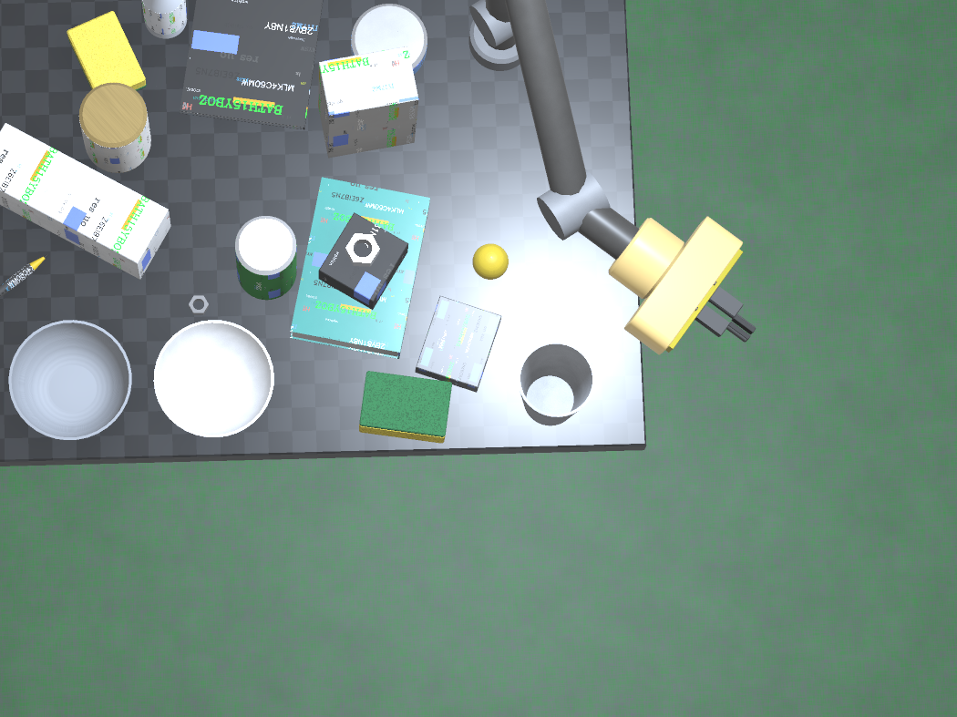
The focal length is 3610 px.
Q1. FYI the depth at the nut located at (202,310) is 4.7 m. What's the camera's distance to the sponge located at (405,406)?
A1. About 4.64 m

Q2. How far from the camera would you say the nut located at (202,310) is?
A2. 4.7 m

